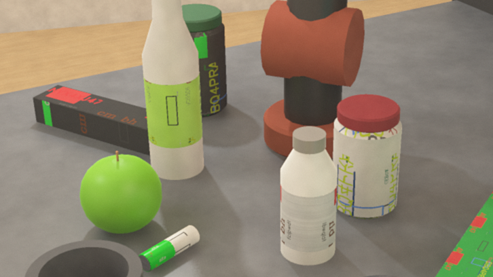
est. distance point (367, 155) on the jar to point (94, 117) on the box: 14.2in
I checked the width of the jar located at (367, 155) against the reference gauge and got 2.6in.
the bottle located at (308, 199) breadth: 2in
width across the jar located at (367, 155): 2.6in
